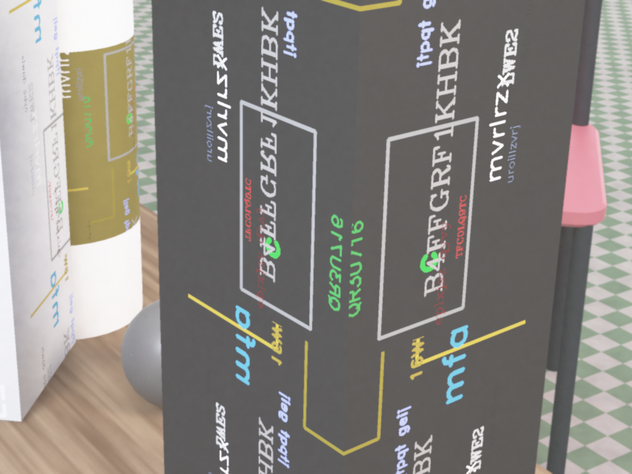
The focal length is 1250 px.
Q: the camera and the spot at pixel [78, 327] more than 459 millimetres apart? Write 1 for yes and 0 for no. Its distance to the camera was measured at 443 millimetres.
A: 0
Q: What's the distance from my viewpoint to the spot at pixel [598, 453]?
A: 1788 millimetres
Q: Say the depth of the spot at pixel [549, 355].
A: 2007 millimetres
